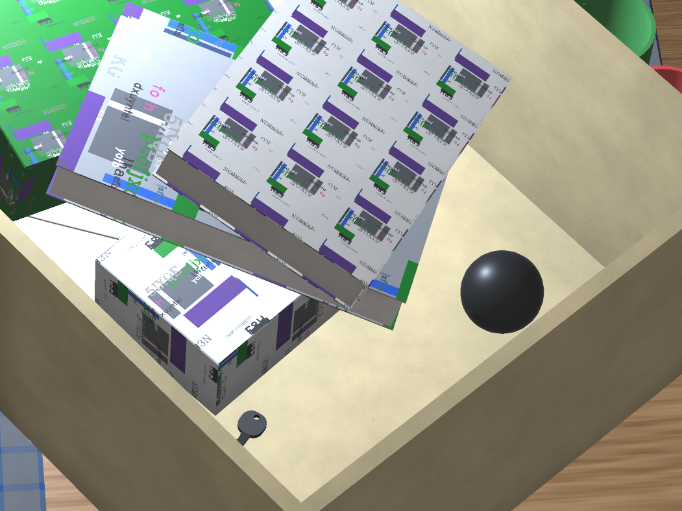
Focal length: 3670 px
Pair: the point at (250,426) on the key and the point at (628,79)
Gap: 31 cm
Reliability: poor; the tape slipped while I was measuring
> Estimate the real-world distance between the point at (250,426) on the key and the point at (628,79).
34 cm or so.
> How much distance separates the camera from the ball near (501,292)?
Depth: 246 cm.
